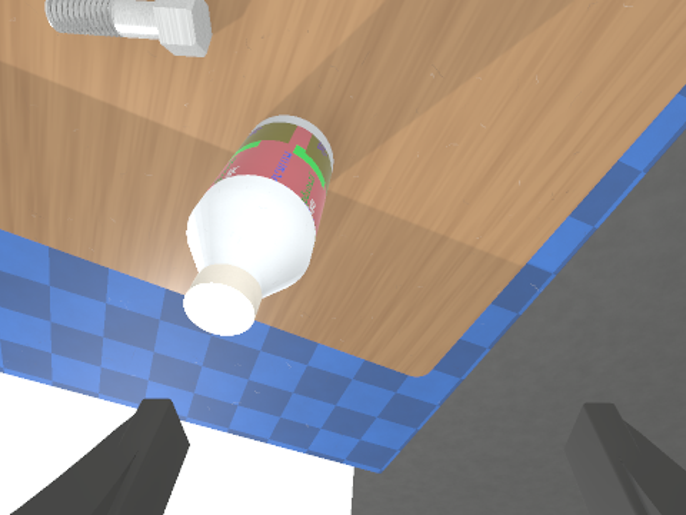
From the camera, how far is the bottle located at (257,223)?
0.199 m.
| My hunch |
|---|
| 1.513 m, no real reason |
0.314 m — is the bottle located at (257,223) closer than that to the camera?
Yes.
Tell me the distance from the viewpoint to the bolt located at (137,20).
0.246 m.
